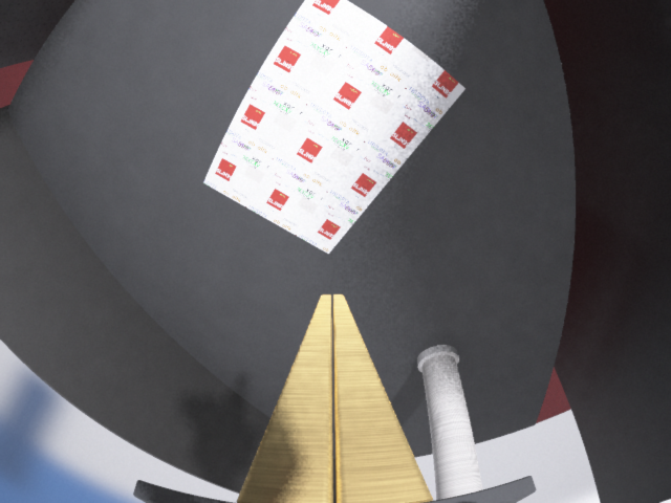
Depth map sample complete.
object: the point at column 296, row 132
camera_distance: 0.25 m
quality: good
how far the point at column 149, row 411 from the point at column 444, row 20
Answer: The 3D distance between the point at column 149, row 411 and the point at column 444, row 20 comes to 0.573 m.
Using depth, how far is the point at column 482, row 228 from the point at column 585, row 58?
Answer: Measured point to point, the point at column 482, row 228 and the point at column 585, row 58 are 0.303 m apart.
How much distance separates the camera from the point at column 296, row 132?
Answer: The scene depth at the point at column 296, row 132 is 0.25 m.
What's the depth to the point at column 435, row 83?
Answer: Along the camera's viewing axis, the point at column 435, row 83 is 0.217 m out.
